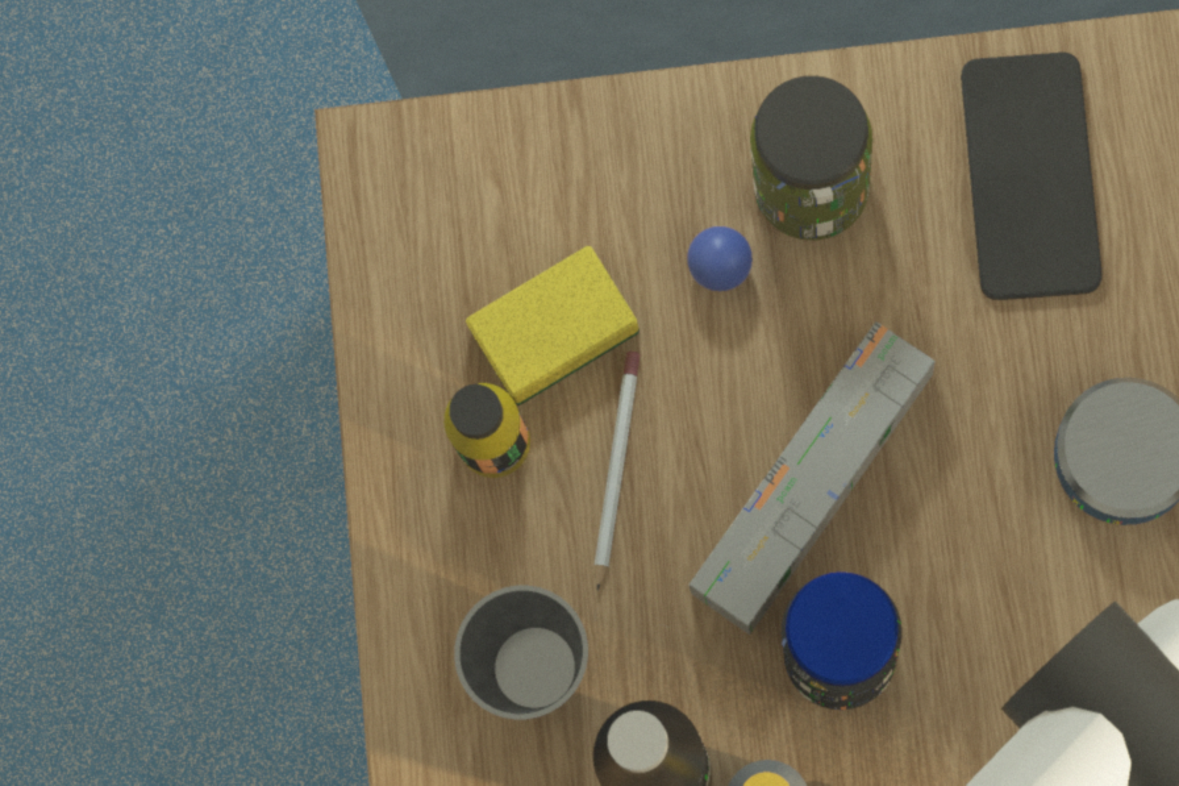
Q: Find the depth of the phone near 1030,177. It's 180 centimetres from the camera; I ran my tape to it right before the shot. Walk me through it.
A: Depth ≈ 180.0 cm, as given
There's nothing to calculate: the depth is 180.0 cm.
